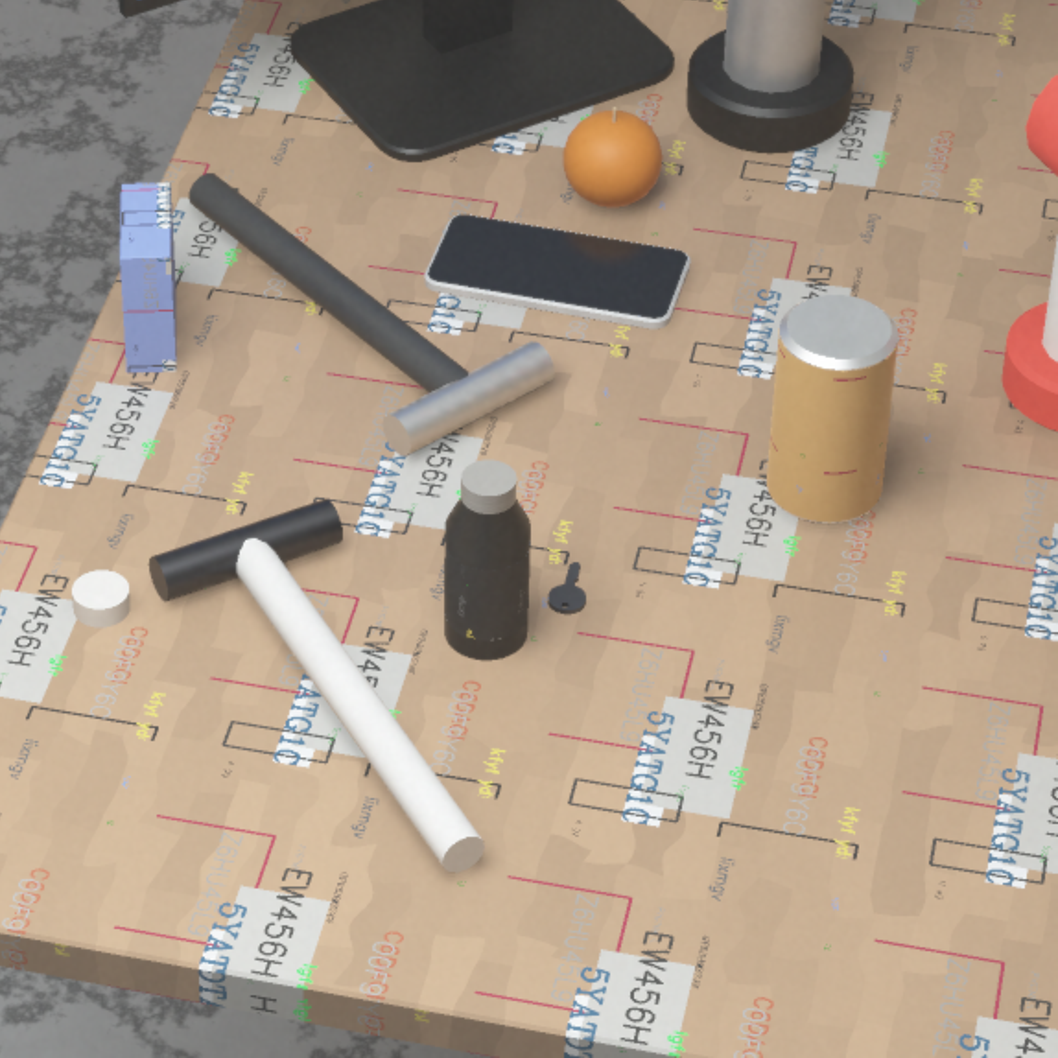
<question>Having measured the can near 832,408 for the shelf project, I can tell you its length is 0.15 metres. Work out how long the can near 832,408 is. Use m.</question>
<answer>0.15 metres</answer>
